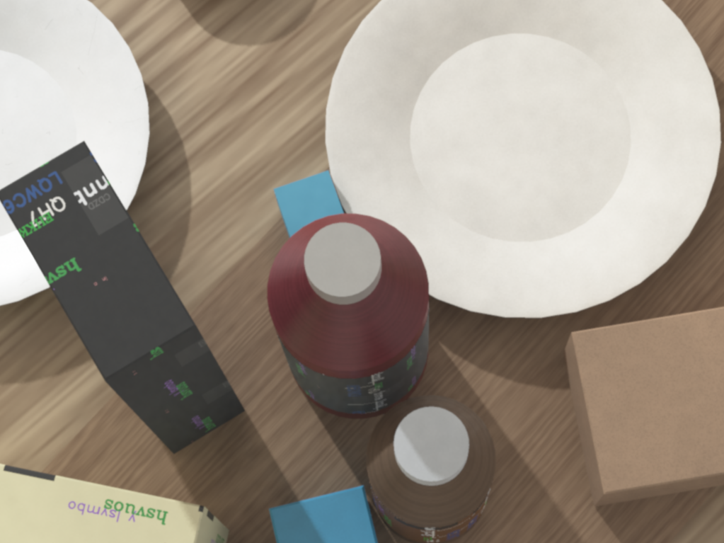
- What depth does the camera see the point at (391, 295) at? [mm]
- 689 mm
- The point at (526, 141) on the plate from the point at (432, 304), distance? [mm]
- 95 mm
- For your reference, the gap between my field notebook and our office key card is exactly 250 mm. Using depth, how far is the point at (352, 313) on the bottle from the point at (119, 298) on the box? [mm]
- 96 mm
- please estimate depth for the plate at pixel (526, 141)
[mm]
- 847 mm
